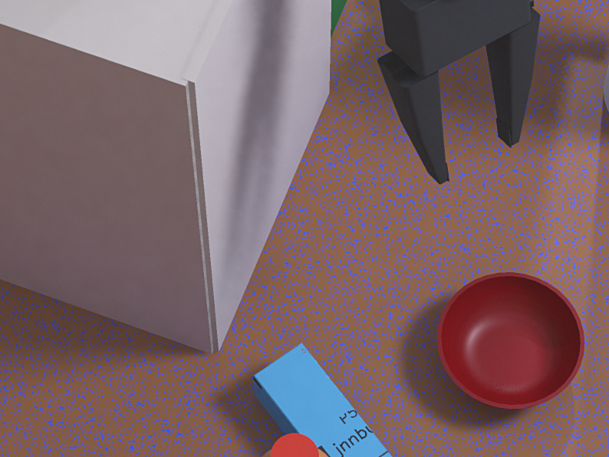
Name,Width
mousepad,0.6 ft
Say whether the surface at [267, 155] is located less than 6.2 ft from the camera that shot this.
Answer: Yes
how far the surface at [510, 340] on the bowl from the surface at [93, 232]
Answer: Somewhere around 1.1 ft.
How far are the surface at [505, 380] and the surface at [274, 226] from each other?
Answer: About 0.7 ft, straight-line.
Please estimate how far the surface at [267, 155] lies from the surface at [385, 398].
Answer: Around 0.7 ft.
